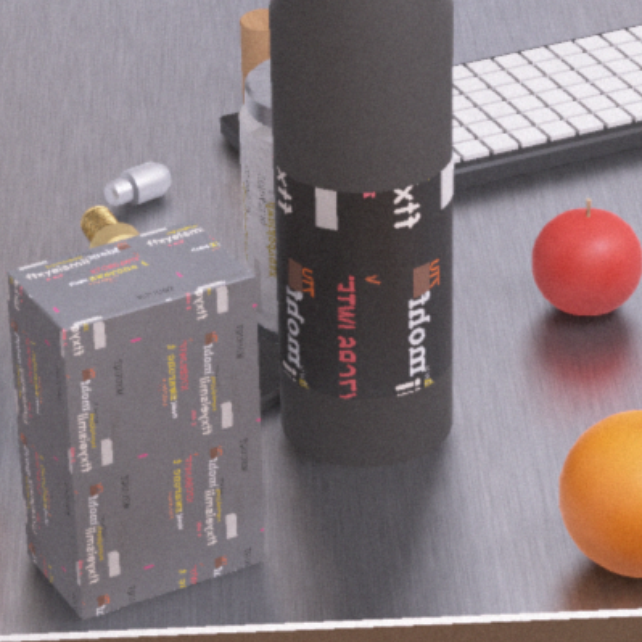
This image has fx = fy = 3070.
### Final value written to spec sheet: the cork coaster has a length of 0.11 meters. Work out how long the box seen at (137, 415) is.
0.17 meters

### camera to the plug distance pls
1.77 meters

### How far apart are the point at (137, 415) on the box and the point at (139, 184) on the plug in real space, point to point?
0.4 meters

